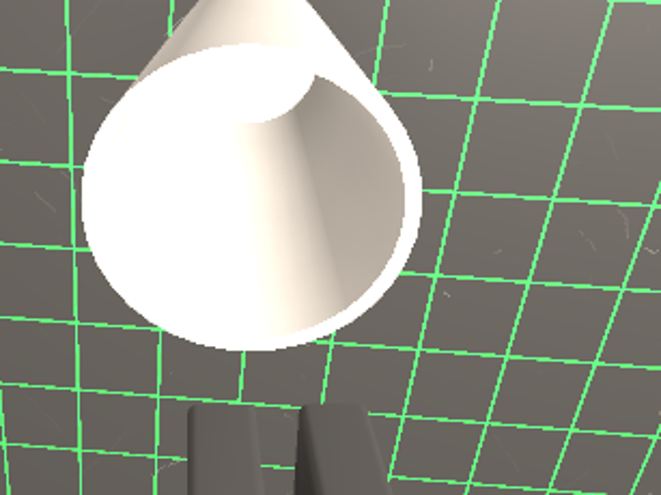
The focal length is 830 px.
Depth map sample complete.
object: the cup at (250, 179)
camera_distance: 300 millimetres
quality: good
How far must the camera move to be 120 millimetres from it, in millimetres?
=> 180 millimetres
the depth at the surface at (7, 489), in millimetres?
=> 433 millimetres
